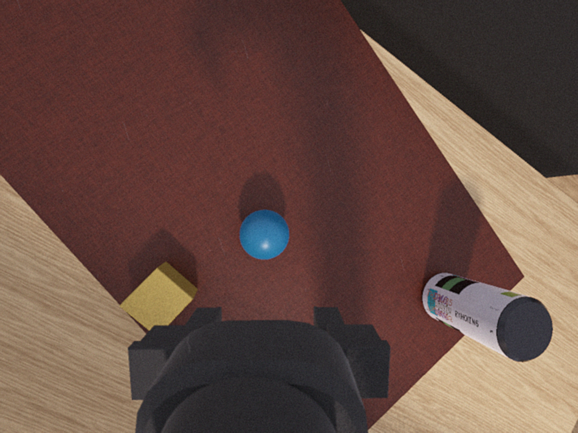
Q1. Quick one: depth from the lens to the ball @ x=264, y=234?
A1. 297 millimetres

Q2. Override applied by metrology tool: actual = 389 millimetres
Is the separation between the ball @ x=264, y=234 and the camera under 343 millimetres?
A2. no

